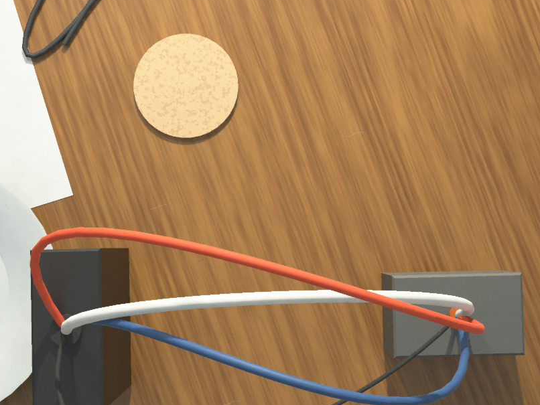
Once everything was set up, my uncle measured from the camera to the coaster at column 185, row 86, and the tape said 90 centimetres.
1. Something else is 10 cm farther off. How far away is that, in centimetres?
100
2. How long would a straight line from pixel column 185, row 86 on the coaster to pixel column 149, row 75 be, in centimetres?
3.4
